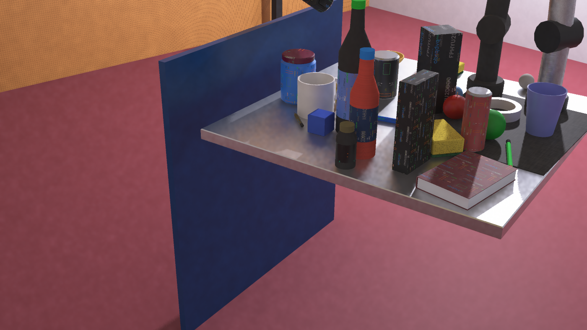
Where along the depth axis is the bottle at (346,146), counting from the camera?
139 centimeters
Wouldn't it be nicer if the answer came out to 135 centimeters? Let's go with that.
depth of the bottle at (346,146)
139 centimeters
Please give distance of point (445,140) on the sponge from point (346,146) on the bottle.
22 centimeters
